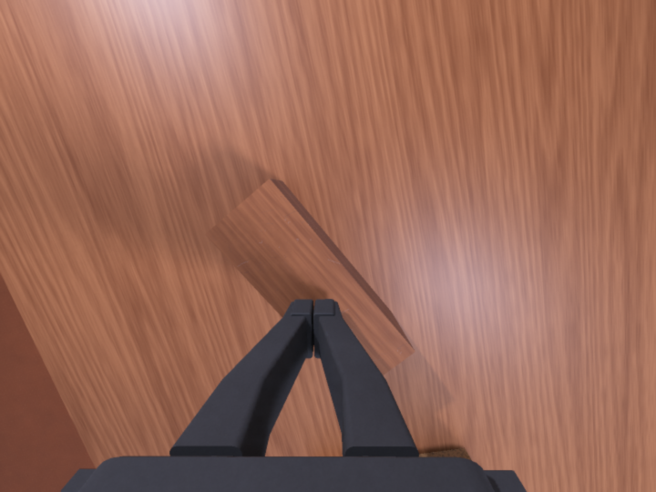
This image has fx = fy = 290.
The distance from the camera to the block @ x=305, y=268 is 15.7 cm.
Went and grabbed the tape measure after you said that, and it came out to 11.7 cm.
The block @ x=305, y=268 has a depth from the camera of 11.7 cm.
